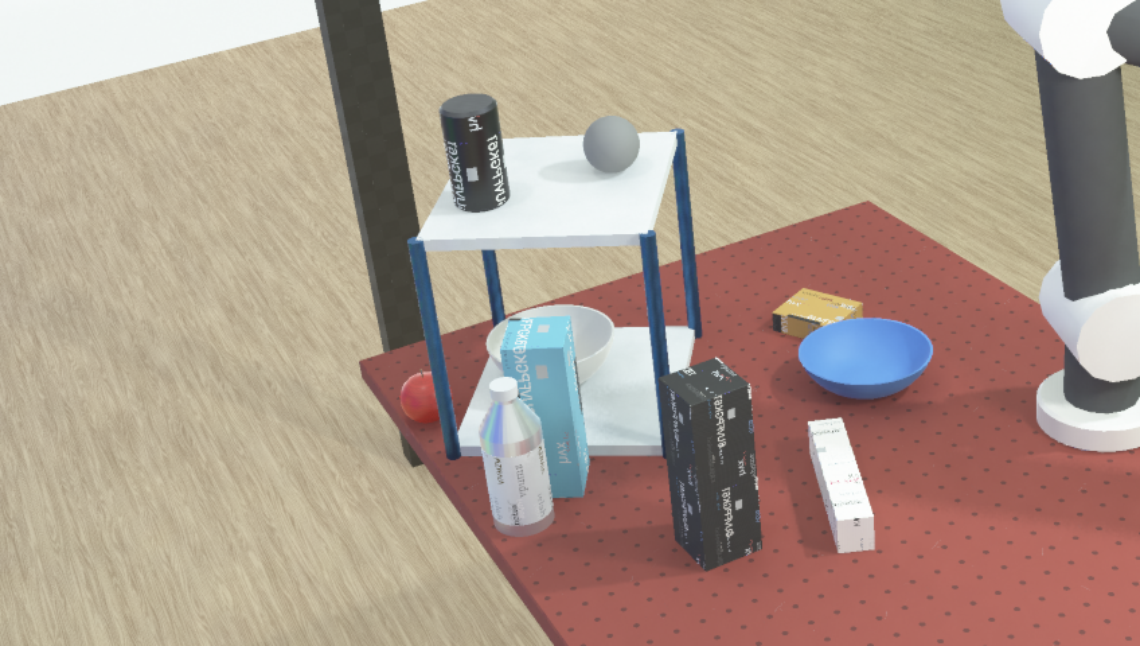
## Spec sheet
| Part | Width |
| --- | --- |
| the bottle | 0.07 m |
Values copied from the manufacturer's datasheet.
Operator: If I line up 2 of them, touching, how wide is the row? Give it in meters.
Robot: 0.14
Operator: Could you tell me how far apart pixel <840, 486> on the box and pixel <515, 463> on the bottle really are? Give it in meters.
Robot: 0.37
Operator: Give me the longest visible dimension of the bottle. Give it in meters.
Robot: 0.2
